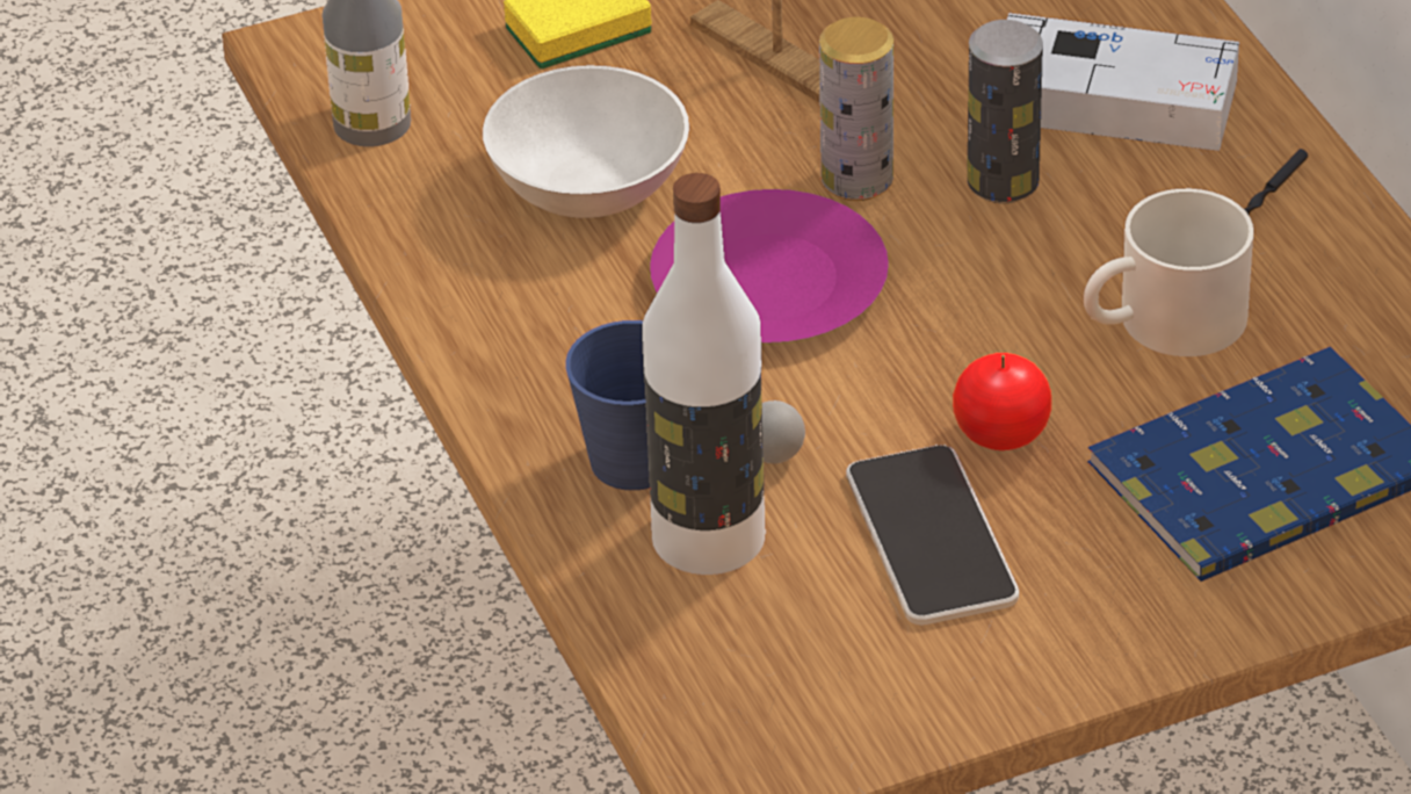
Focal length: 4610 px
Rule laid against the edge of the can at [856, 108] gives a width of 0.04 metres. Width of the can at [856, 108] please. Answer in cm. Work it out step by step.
True span ≈ 4.0 cm (as stated)
There's nothing to calculate: the width is 4.0 cm.
